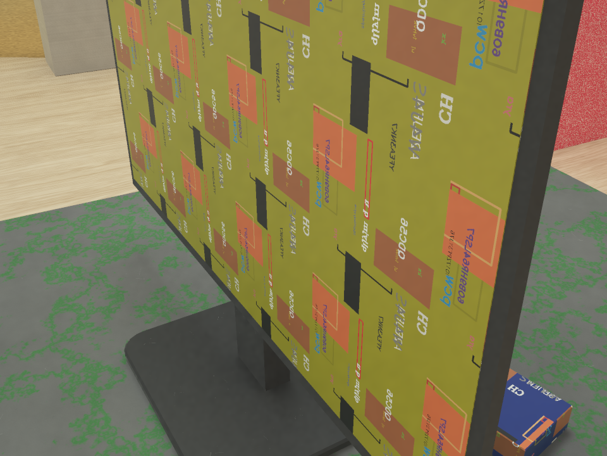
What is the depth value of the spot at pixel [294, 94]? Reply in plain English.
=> Relative to the camera, the spot at pixel [294, 94] sits at a depth of 14.9 inches.
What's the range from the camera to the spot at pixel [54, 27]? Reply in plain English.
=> The camera sees the spot at pixel [54, 27] at a depth of 131.8 inches.
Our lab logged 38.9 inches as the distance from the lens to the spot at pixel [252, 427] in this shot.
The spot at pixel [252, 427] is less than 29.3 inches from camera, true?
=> no
